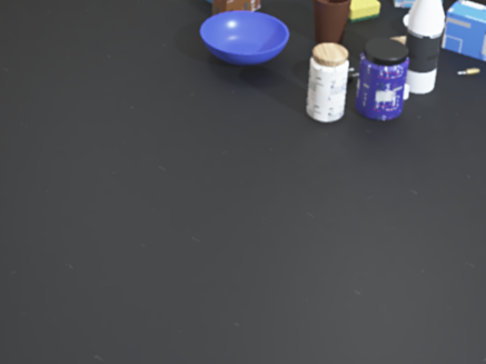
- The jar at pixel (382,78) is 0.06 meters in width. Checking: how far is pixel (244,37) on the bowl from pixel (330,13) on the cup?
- 0.13 meters
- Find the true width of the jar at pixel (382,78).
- 0.06 meters
